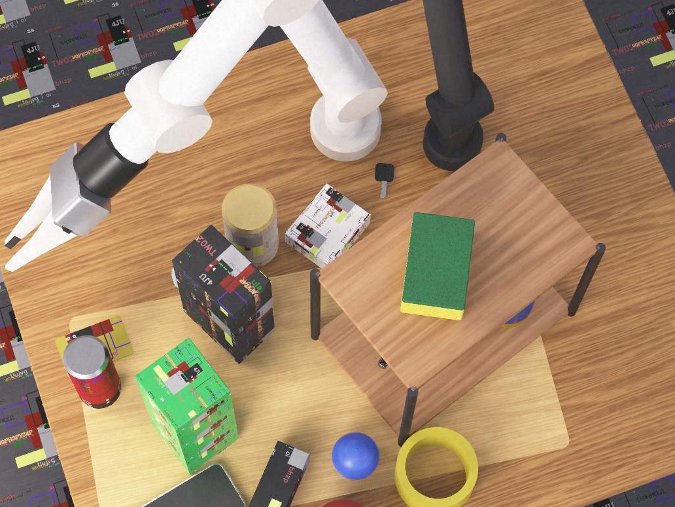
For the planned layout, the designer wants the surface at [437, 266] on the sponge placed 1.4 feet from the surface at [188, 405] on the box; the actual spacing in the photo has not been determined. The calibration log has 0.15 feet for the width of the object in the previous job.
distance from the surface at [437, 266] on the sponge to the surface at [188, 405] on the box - 1 foot
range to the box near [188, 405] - 5.7 feet
